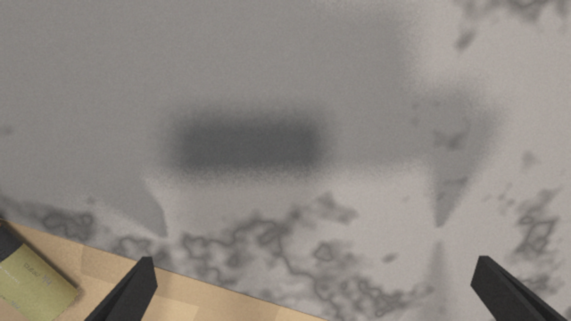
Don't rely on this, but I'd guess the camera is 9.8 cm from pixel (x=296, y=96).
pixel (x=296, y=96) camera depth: 9.1 cm
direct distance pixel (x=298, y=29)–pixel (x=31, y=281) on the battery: 11.4 cm
